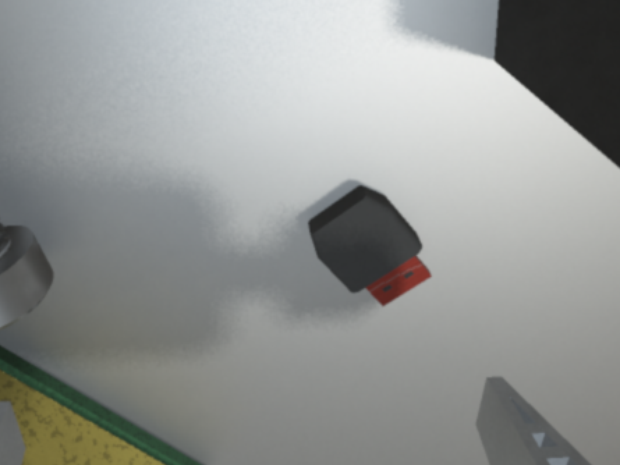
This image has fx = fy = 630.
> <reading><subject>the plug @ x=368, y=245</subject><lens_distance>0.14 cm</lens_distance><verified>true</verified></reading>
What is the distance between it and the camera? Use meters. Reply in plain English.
It looks closer to 0.14 m, so I'd double-check that 0.14 cm.
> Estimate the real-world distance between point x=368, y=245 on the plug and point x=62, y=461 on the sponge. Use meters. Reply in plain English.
~0.09 m
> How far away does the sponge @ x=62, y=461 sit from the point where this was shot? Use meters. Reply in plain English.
That's 0.15 m.
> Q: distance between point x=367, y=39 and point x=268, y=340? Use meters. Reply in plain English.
Somewhere around 0.08 m.
